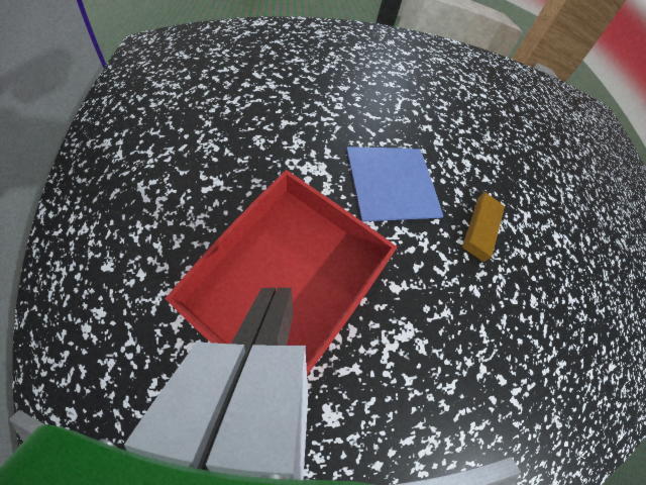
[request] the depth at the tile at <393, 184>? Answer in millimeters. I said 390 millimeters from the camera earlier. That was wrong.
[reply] I'd estimate 289 millimeters.
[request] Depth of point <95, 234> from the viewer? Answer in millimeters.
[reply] Maybe 233 millimeters.
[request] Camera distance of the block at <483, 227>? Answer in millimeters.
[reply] About 268 millimeters.
